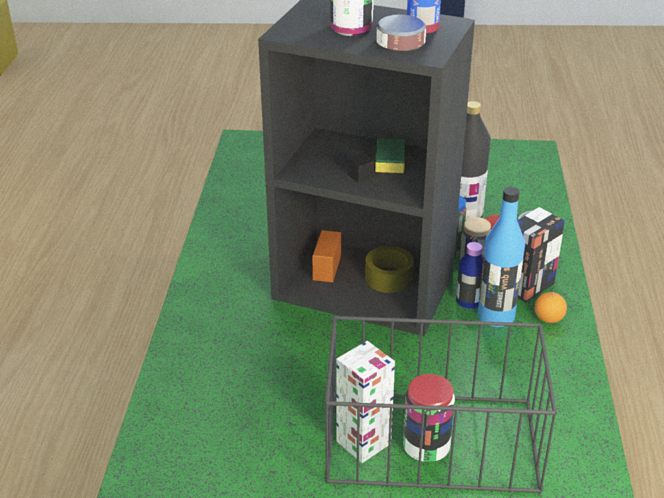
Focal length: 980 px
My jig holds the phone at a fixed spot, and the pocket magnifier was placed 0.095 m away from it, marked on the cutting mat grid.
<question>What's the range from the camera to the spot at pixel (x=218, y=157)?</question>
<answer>Depth: 2.52 m.</answer>
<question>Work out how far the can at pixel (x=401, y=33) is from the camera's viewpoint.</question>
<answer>Roughly 1.64 m.</answer>
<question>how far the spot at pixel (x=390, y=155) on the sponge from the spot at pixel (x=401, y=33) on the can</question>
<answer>It comes to 0.3 m.</answer>
